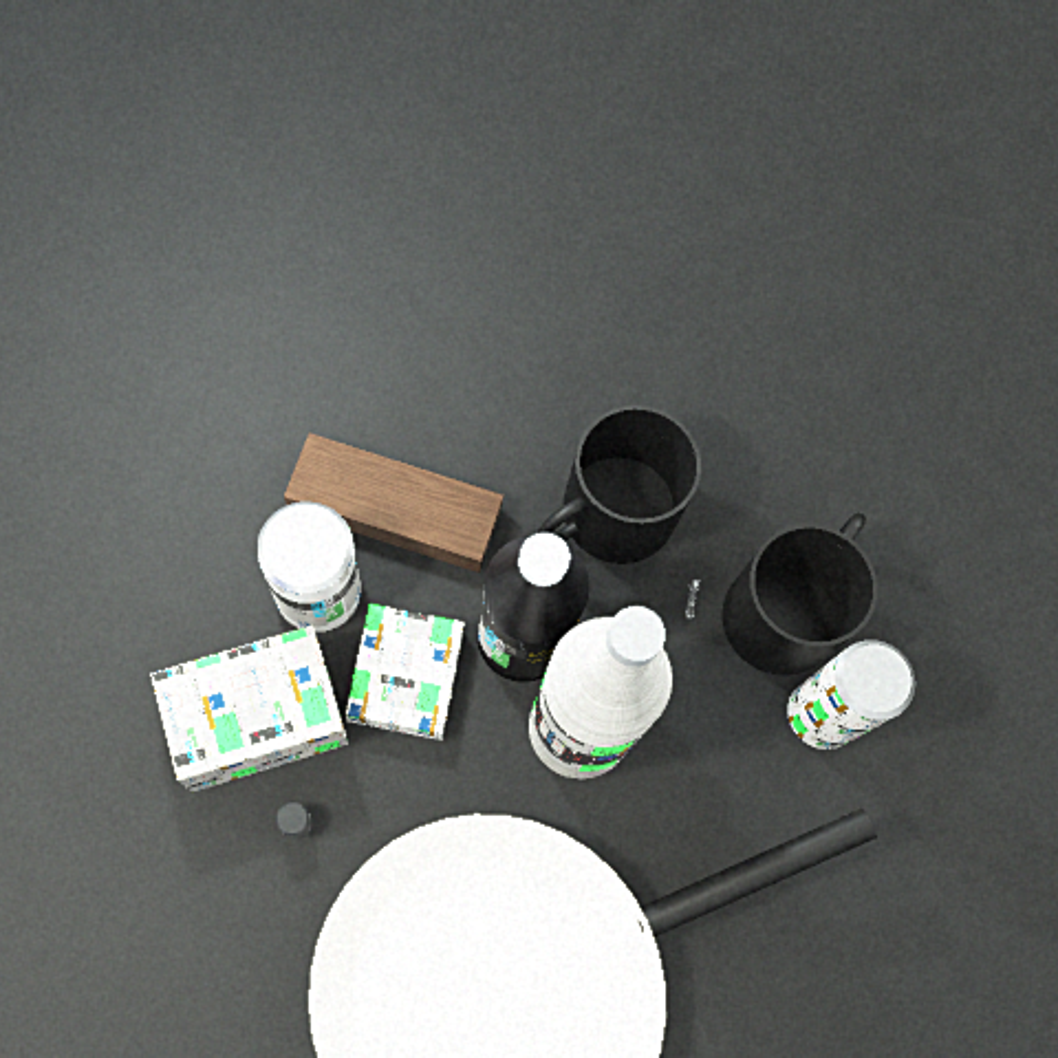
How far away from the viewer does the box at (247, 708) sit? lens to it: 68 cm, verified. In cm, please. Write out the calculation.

Distance from the camera = 68.0 cm (as stated)
No estimate is needed, so the answer is 68.0 cm.
